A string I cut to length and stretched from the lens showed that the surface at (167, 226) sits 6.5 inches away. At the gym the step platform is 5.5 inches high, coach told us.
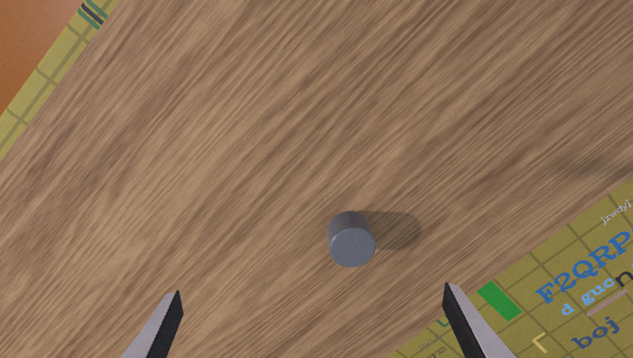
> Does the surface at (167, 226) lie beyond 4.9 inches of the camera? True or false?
True
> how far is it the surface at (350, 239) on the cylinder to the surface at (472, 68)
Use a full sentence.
Measured in 3D, the distance from the surface at (350, 239) on the cylinder to the surface at (472, 68) is 3.1 inches.
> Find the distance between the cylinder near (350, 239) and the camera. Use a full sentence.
In camera coordinates, the cylinder near (350, 239) has a depth of 6.1 inches.
